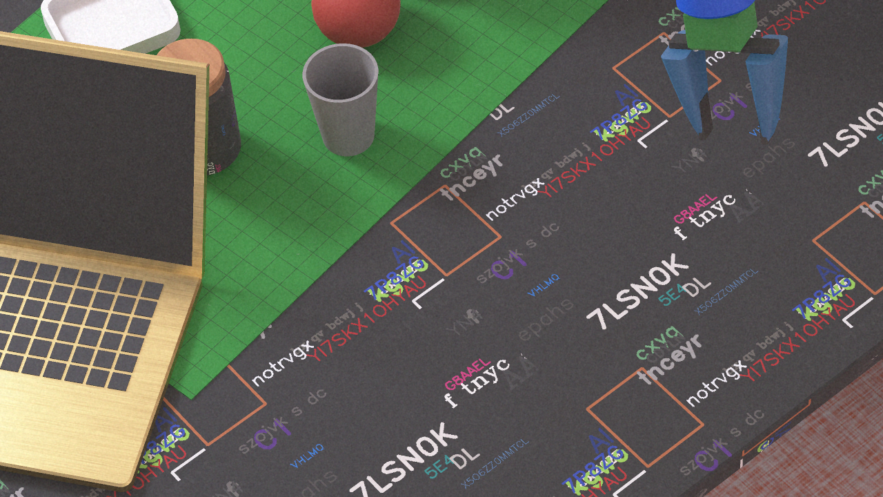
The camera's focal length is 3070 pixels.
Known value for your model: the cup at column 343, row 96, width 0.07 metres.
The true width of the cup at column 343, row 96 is 0.07 metres.
